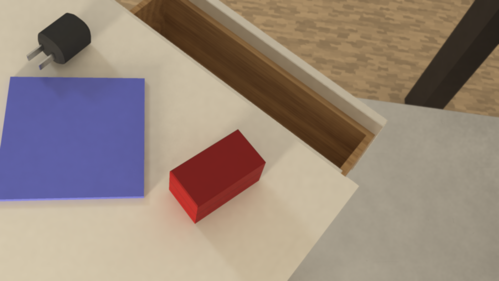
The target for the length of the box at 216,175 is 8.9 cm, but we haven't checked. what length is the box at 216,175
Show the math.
Depth: about 40.3 cm
Opposite edges: (177, 200), (254, 148)
Span in pixels = sqrt((254 - 177)^2 + (200 - 148)^2) = 93 px
Focal length: about 550 px
Real span = depth * span in pixels / focal length = 40.3 * 93 / 550 = 6.8 cm
